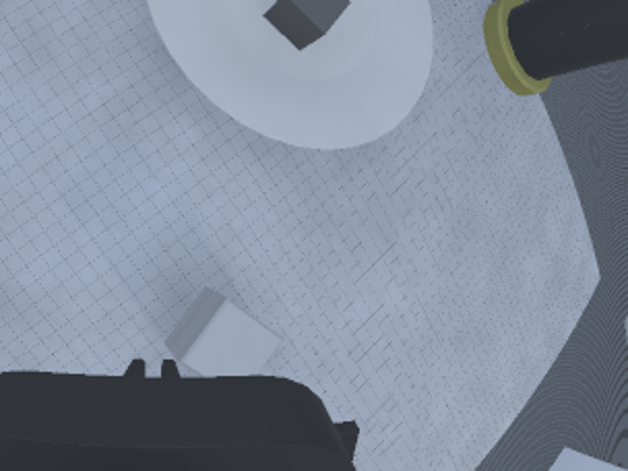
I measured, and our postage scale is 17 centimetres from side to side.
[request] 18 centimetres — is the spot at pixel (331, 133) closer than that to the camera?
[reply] no
